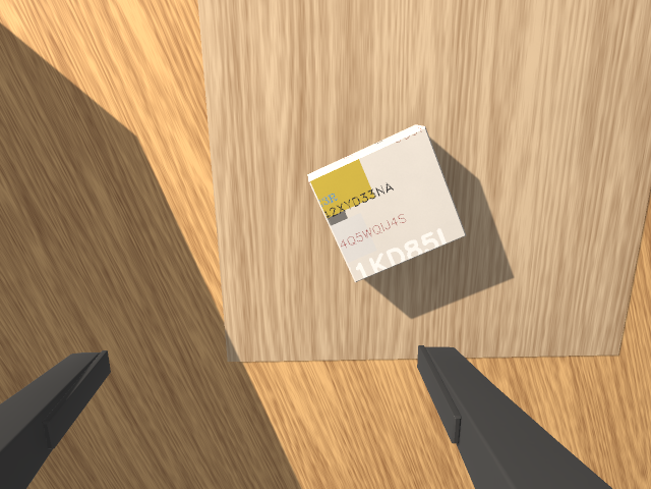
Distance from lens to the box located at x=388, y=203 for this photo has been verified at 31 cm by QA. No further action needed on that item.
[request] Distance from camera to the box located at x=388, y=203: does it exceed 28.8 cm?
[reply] Yes.
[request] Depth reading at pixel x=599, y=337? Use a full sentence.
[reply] In camera coordinates, pixel x=599, y=337 has a depth of 37.9 cm.
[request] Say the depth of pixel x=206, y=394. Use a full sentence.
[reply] Seen from the camera, pixel x=206, y=394 lies at a depth of 38.1 cm.
